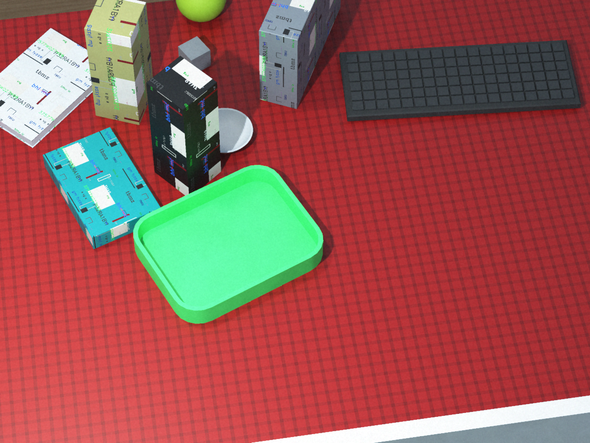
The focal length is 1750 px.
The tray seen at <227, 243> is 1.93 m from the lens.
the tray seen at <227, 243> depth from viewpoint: 1.93 m
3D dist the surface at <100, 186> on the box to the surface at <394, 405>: 0.42 m
